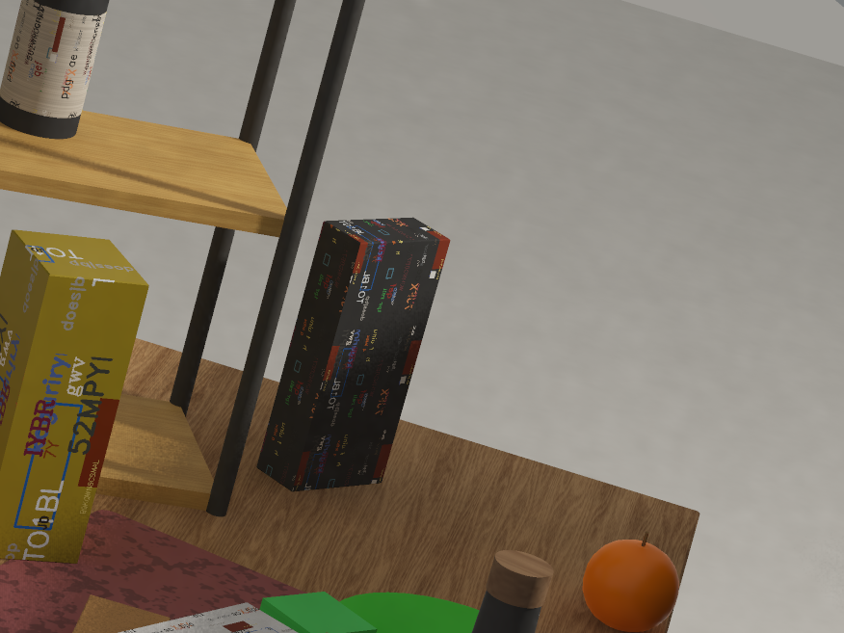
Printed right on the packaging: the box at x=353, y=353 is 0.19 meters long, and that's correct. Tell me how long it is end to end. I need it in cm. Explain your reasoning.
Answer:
Real size = 19.0 cm (your figure)
There's nothing to calculate: the length is 19.0 cm.
